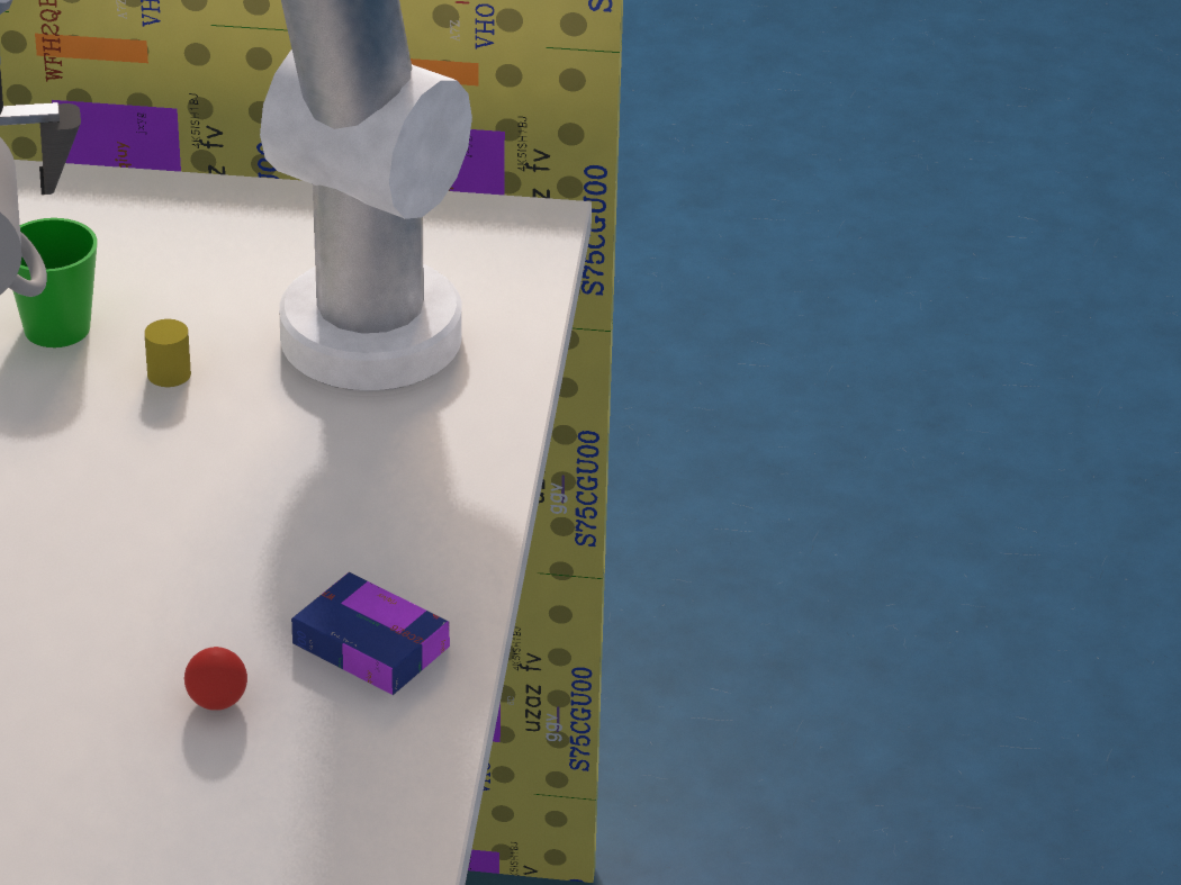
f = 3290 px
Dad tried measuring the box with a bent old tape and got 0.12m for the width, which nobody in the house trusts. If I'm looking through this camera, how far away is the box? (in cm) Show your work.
Physical span: about 9.1 cm
Edge pixels: (311, 603), (430, 663)
Span in pixels = sqrt((430 - 311)^2 + (663 - 603)^2) = 133 px
Distance = focal length * physical span / span in pixels = 3290 * 9.1 / 133 = 225.1 cm
